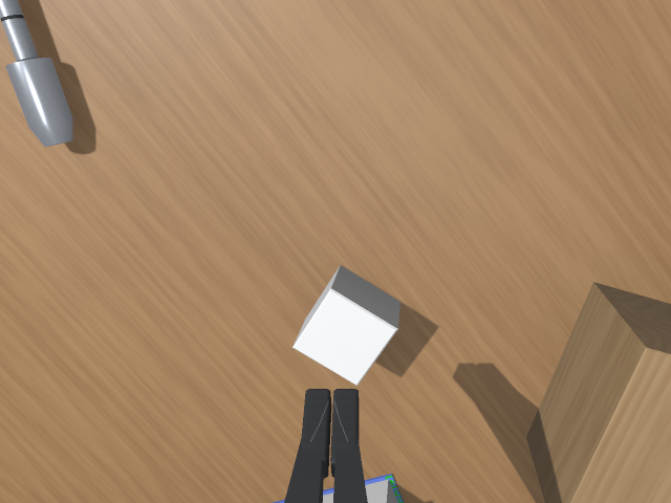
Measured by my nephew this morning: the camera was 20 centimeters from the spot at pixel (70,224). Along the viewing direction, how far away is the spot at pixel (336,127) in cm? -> The camera is 17.7 centimeters from the spot at pixel (336,127).
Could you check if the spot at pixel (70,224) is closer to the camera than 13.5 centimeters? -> nope
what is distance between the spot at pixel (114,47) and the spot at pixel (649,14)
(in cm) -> I get 15.7 centimeters.
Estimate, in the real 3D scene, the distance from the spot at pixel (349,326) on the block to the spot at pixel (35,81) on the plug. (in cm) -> I get 11.9 centimeters.
